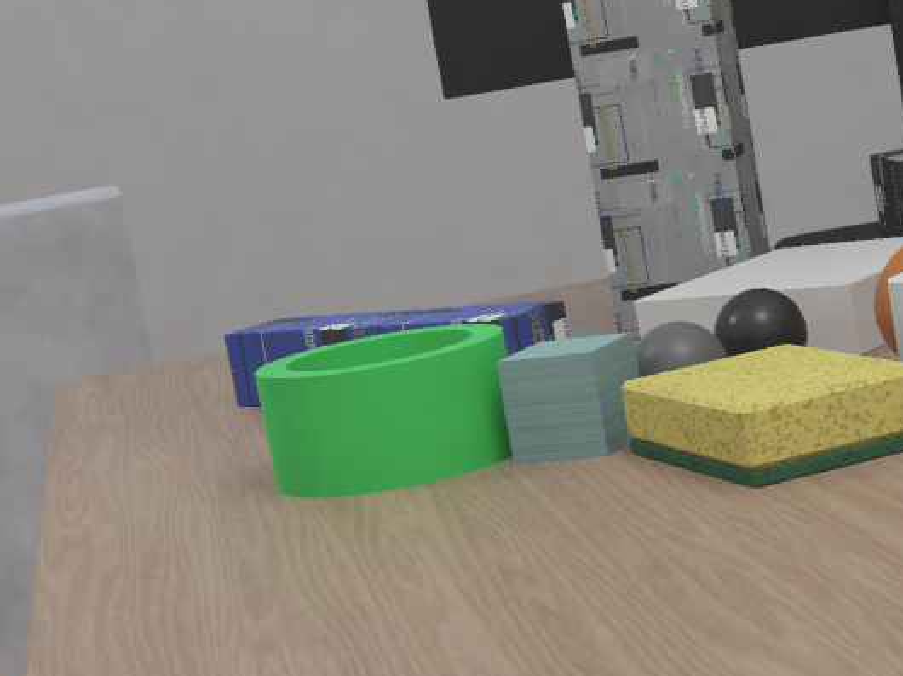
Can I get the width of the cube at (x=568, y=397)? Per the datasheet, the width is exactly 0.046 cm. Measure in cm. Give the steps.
0.046 cm can't be right, so I'll go by the picture.
Distance from the camera ≈ 101.2 cm
Edge pixels: (504, 406), (621, 393)
Size in pixels = √((621 - 504)² + (406 - 393)²) = 118 px
Focal length ≈ 2620 px
Physical size = distance from the camera · size in pixels / focal length = 101.2 · 118 / 2620 = 4.6 cm
